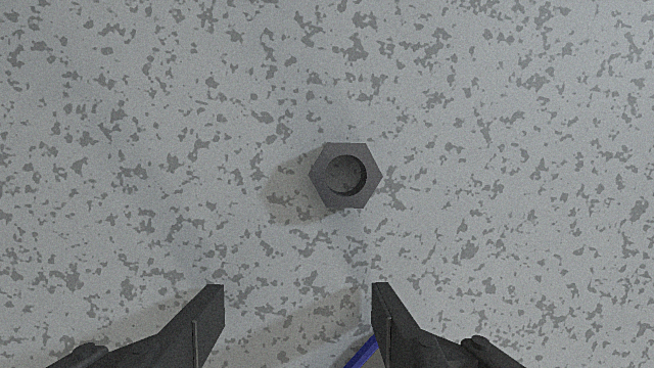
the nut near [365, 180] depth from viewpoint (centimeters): 11
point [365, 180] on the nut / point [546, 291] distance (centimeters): 10.6
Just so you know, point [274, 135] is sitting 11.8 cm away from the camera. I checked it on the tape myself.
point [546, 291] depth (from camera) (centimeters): 13.1
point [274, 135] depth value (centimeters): 11.8
